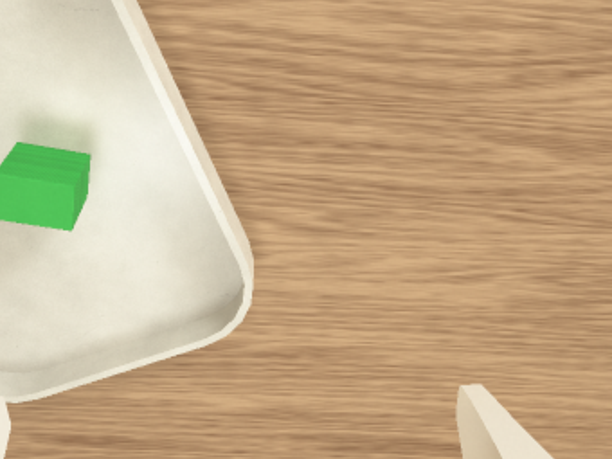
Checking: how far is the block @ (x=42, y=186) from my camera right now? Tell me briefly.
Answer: Looks like 0.323 meters.
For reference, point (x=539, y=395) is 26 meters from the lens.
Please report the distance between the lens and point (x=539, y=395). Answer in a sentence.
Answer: I think there's been a mix-up: it looks like 0.447 meters, not 26 meters.
